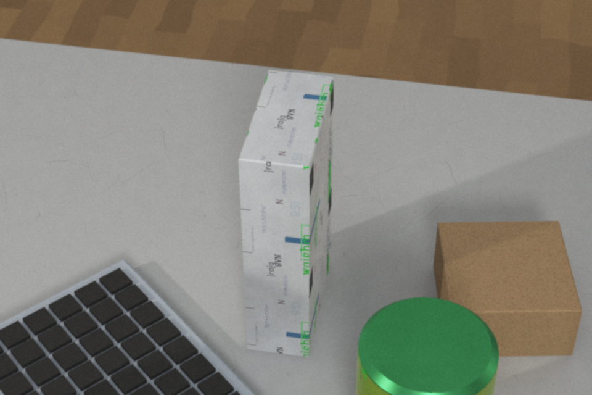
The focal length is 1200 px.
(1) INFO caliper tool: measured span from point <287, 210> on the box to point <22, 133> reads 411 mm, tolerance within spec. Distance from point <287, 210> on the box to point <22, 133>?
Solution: 411 mm
